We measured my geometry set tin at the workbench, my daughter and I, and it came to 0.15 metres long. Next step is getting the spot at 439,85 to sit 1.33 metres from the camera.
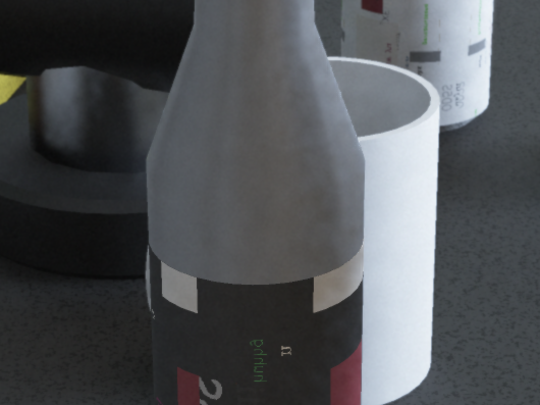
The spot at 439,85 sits 0.88 metres from the camera.
